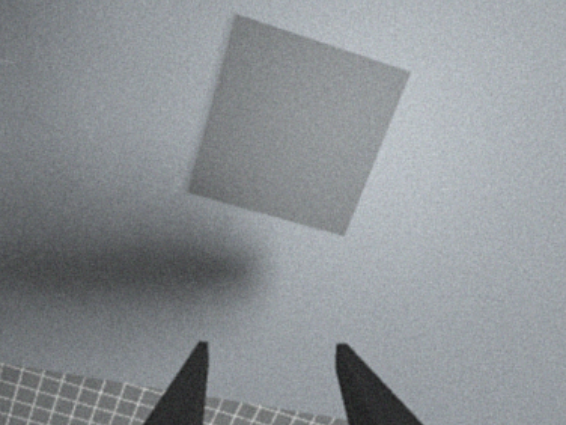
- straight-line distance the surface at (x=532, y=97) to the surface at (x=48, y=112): 21.2 cm.
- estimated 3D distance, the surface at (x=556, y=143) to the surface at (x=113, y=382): 24.9 cm.
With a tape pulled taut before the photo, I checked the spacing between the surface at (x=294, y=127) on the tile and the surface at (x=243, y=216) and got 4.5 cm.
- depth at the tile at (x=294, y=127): 18.7 cm.
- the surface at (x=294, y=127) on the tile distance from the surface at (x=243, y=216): 4.5 cm.
